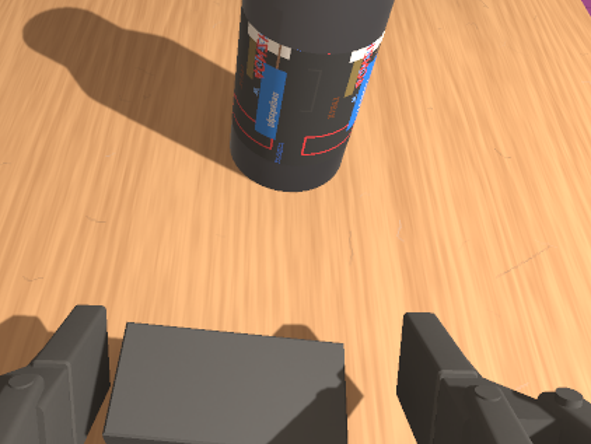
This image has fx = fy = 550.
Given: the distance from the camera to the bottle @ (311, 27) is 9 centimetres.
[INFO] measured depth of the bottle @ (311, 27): 9 centimetres.
